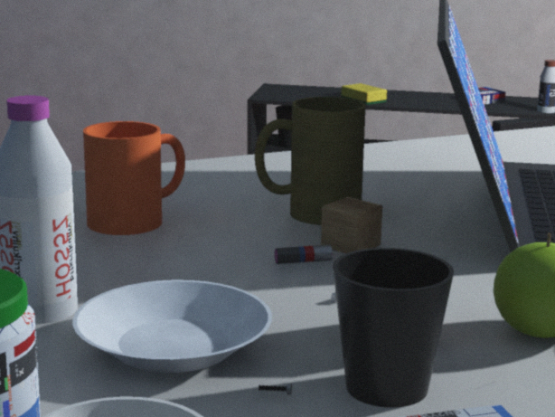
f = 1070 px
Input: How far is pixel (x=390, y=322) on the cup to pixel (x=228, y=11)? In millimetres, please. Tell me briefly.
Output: Close to 3754 mm.
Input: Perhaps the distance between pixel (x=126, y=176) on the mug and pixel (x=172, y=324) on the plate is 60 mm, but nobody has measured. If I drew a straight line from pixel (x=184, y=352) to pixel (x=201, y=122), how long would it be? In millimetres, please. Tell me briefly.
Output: Somewhere around 3745 mm.
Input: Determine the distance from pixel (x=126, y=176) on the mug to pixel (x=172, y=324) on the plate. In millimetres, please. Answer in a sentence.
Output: I get 230 mm.
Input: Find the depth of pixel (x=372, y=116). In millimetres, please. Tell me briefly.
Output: About 4337 mm from the camera.
